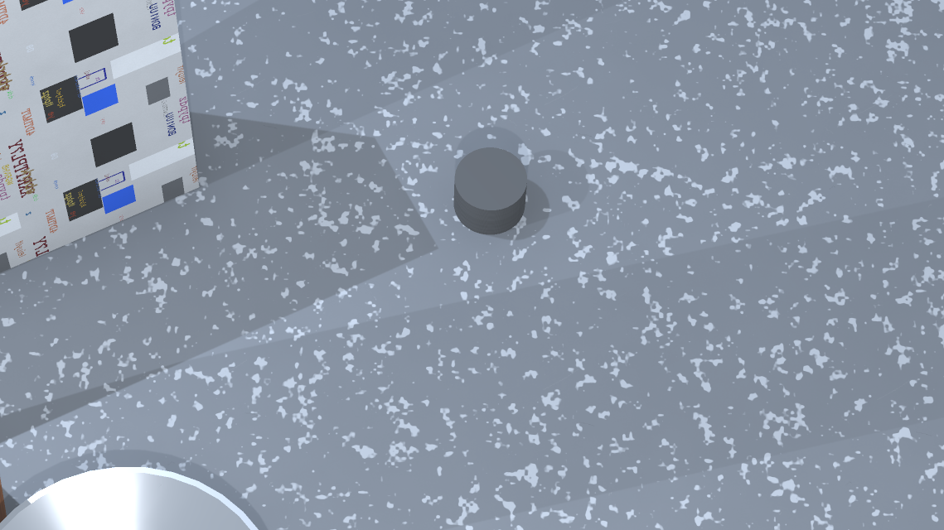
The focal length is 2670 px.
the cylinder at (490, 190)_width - 0.04 m.
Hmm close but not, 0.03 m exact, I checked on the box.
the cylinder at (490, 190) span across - 0.03 m.
